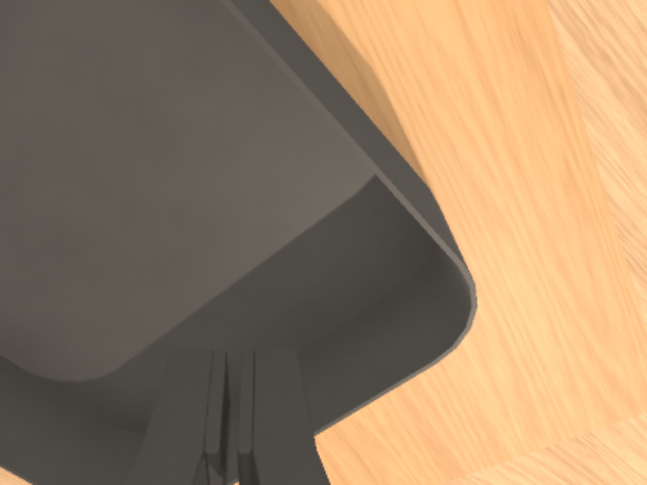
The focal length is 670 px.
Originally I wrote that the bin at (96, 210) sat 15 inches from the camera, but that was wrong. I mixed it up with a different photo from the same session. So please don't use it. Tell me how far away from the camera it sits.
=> approx. 11 inches
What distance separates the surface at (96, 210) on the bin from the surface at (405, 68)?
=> approx. 5 inches
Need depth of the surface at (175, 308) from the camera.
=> approx. 12 inches
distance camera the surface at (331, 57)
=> approx. 10 inches
